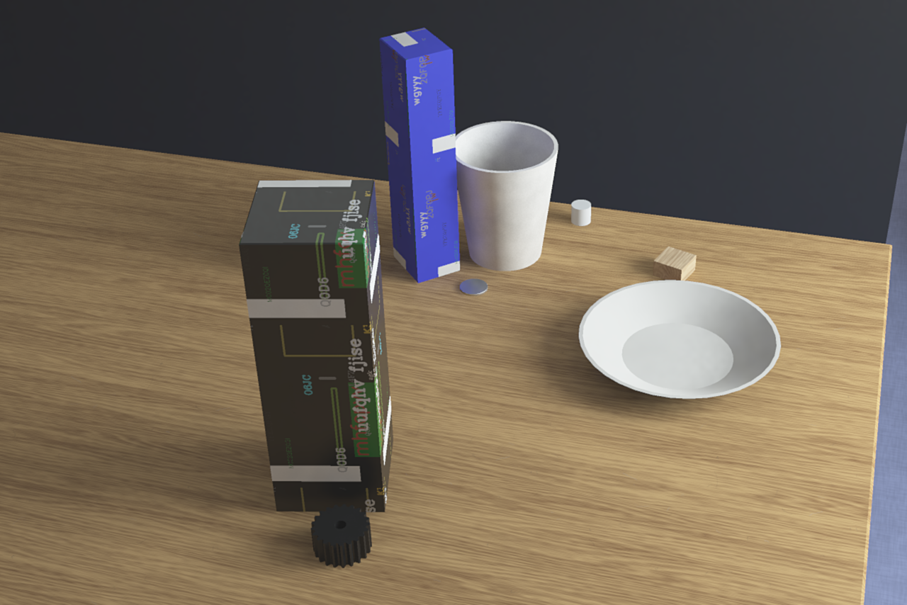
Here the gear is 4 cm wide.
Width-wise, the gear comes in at 4 cm.
